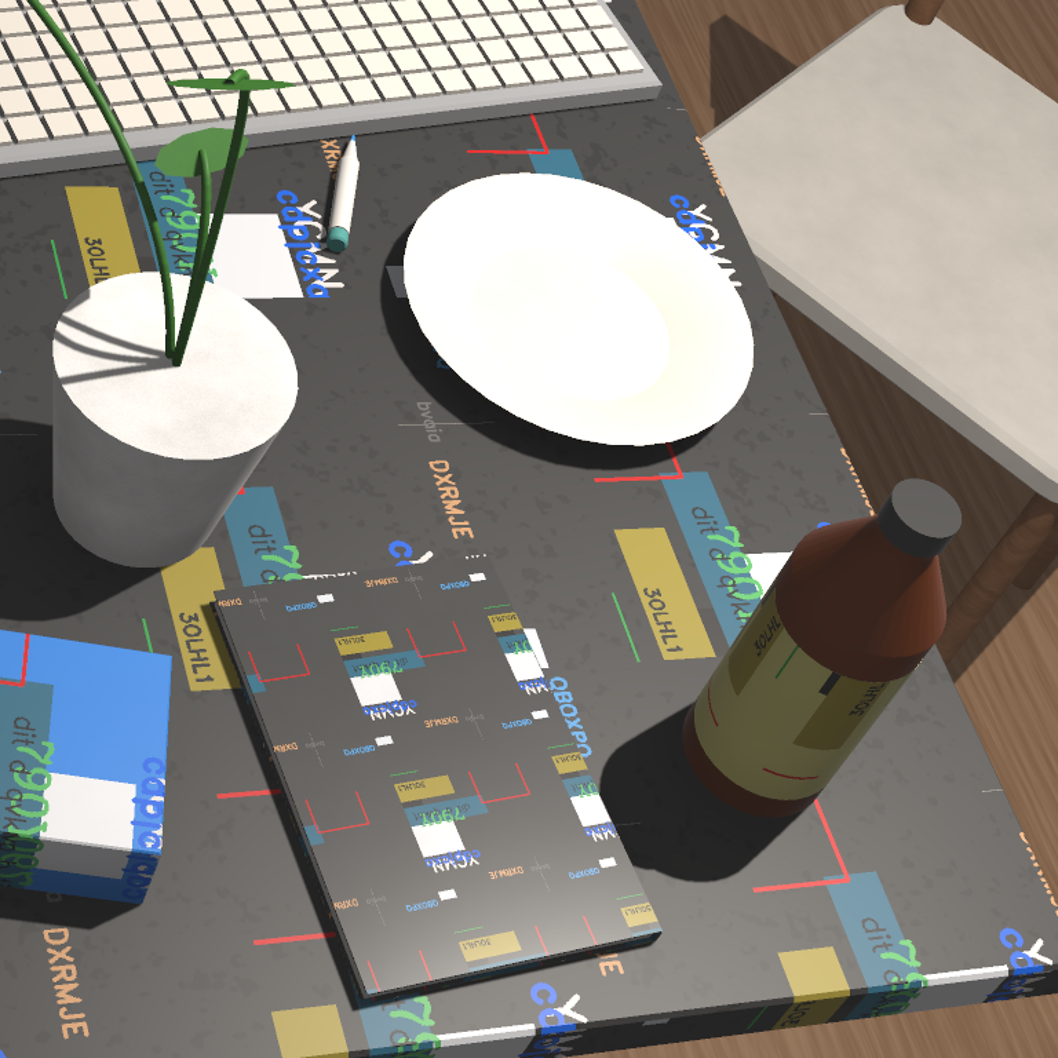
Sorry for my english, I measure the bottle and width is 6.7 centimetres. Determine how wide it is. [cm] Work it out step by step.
Real size ≈ 6.7 cm (from the question)
There's nothing to calculate: the width is 6.7 cm.
